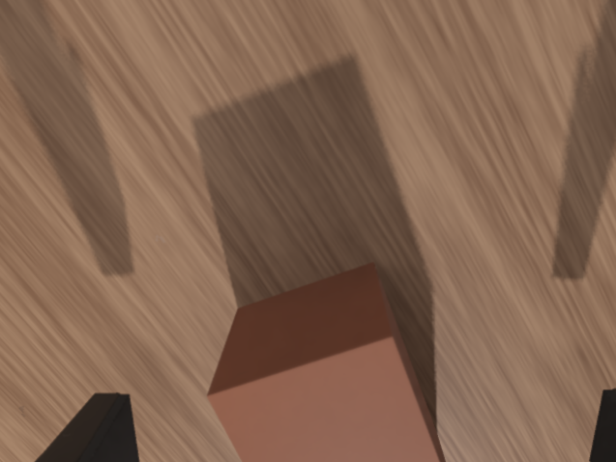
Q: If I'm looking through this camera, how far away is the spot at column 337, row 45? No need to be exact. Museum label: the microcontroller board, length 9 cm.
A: About 11 cm.
